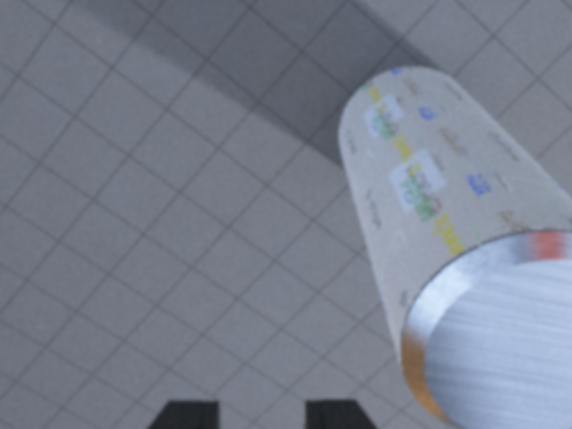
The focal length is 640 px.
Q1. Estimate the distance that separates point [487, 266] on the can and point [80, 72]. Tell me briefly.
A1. About 17.4 cm, straight-line.

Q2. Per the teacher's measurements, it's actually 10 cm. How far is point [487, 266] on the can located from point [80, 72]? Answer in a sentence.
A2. The stated value is 10 cm.

